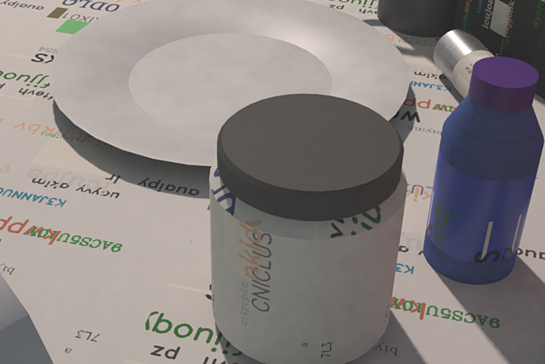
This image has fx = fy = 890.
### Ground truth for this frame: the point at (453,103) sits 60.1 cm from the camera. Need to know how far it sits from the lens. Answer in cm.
60.1 cm

